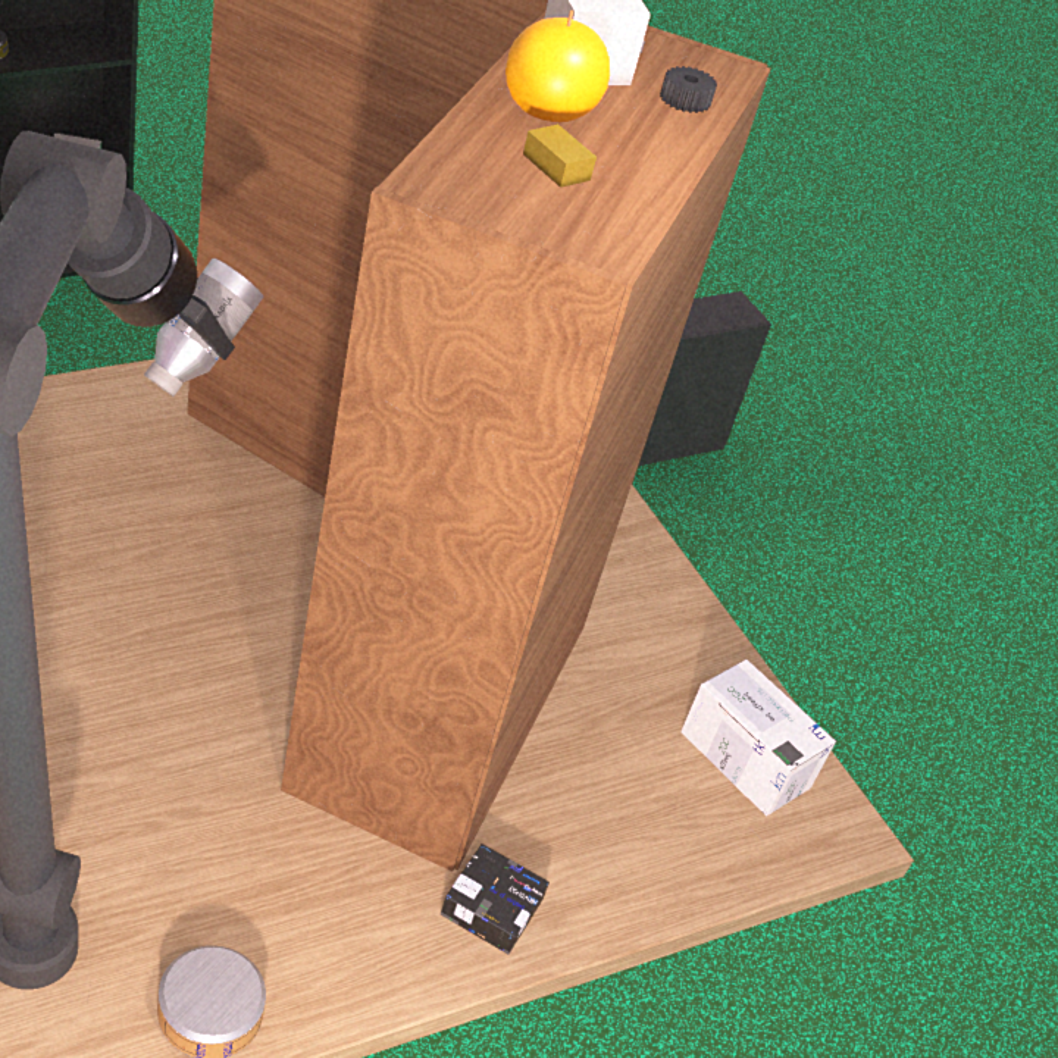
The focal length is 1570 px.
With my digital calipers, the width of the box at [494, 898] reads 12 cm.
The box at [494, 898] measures 12 cm across.
